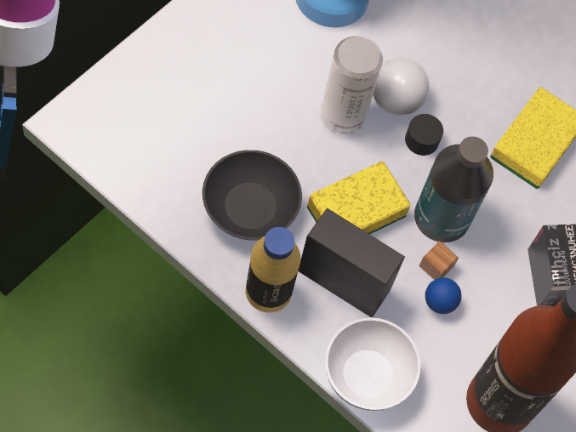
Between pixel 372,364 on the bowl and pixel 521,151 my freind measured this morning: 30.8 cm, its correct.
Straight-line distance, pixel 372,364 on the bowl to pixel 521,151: 30.8 cm.
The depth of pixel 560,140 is 151.9 cm.
